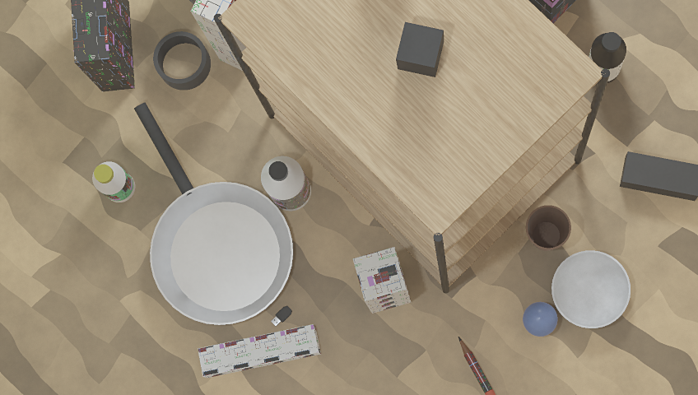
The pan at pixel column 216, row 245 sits 2.71 metres from the camera.
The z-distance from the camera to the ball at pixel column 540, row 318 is 2.6 metres.
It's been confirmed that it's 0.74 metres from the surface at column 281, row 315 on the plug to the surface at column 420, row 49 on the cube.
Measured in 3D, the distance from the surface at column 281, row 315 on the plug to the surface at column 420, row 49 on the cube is 0.74 metres.
